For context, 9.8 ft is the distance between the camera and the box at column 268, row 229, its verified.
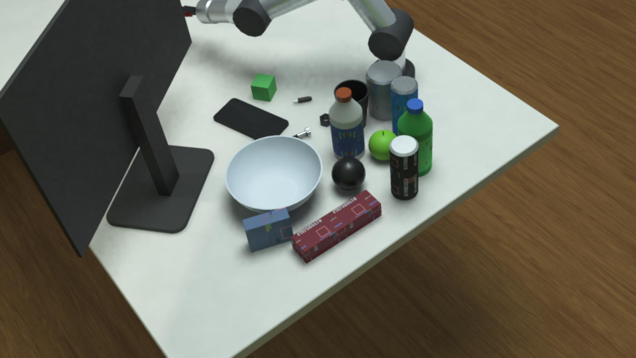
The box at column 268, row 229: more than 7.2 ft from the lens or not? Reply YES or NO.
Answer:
YES
